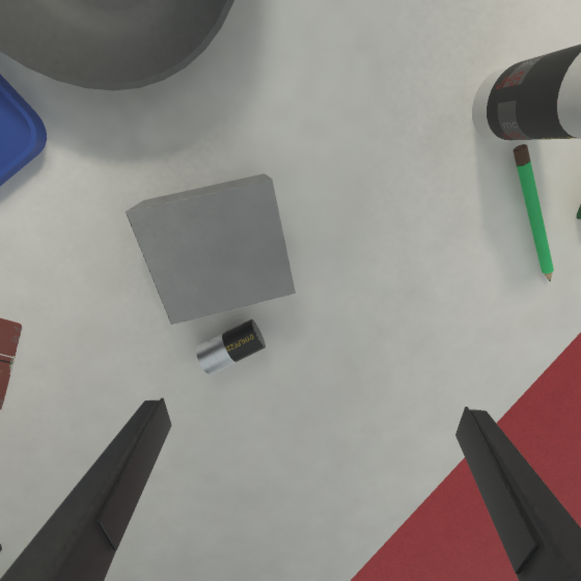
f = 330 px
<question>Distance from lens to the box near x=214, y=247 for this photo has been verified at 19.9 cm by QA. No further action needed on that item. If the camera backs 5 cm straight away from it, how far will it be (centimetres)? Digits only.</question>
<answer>24.9</answer>
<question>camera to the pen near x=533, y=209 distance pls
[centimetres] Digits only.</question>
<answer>27</answer>
